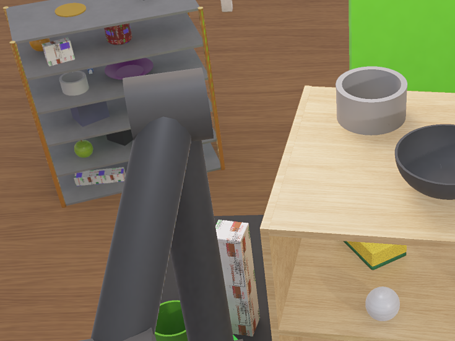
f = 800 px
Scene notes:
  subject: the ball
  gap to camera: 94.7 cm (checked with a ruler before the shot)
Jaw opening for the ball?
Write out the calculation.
Depth ≈ 94.7 cm (your figure)
Edge pixels: (365, 303), (399, 303)
Apparent span = 399 - 365 = 34 px
Real span = depth × apparent span / focal length = 94.7 × 34 / 800 = 4.0 cm
